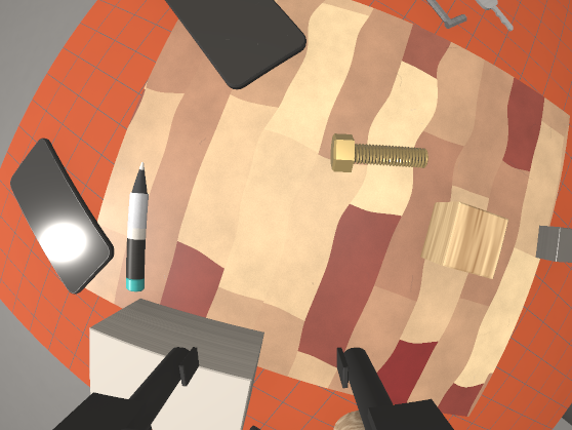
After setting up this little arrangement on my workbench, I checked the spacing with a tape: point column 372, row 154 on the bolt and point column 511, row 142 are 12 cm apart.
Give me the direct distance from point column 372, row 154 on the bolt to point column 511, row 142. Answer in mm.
120

